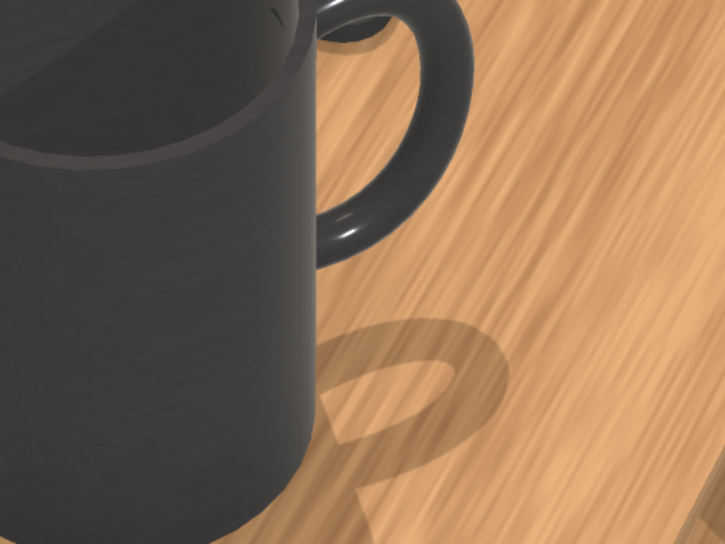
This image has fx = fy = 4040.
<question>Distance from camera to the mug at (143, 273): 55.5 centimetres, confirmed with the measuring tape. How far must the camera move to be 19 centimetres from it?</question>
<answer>36.5 centimetres</answer>
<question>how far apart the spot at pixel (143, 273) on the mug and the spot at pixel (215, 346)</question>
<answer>around 2.3 centimetres</answer>
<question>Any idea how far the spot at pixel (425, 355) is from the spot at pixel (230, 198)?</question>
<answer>around 8.6 centimetres</answer>
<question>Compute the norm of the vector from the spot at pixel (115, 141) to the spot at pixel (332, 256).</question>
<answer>around 3.8 centimetres</answer>
